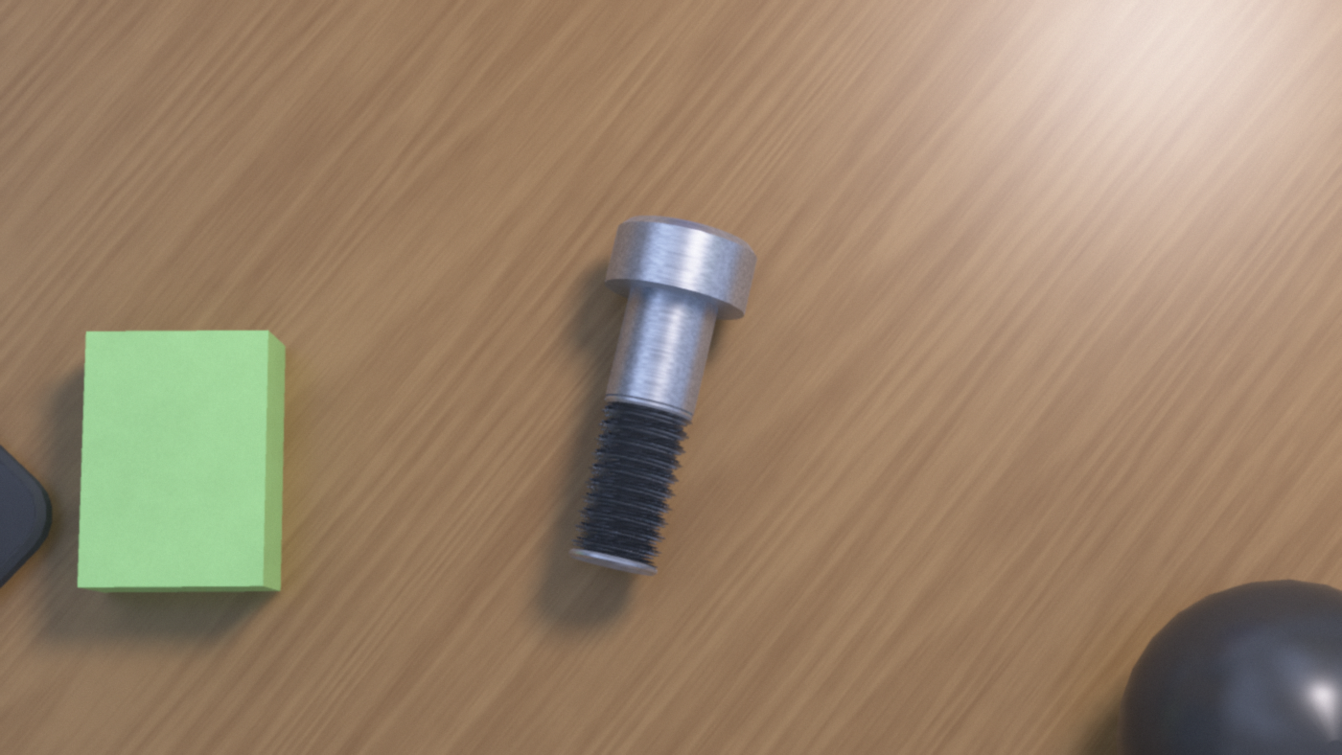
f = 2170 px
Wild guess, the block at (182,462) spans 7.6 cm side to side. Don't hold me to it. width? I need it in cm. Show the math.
Distance ≈ 46.1 cm
Edges: (82, 459), (282, 463)
Size in pixels = √((282 - 82)² + (463 - 459)²) = 200 px
Physical size = distance · size in pixels / focal length = 46.1 · 200 / 2170 = 4.2 cm
